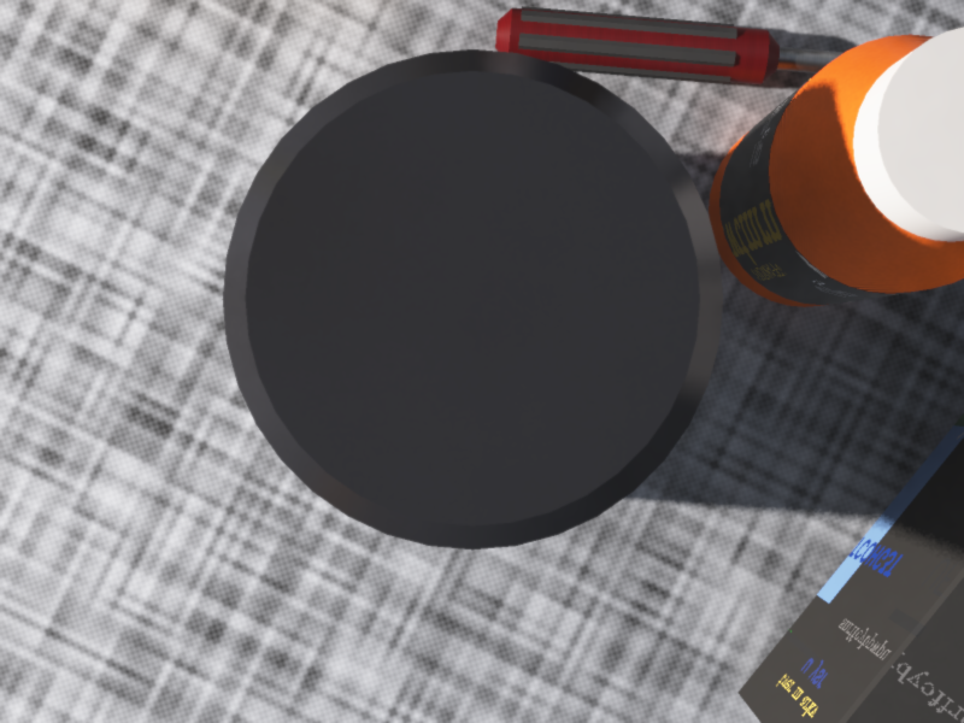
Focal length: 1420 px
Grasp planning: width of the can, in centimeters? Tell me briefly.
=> About 7.3 centimeters across.
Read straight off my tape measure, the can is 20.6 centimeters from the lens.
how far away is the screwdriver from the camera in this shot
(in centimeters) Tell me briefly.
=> The camera is 30.3 centimeters from the screwdriver.
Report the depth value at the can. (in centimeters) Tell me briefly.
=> I'll go with the given 20.6 centimeters.
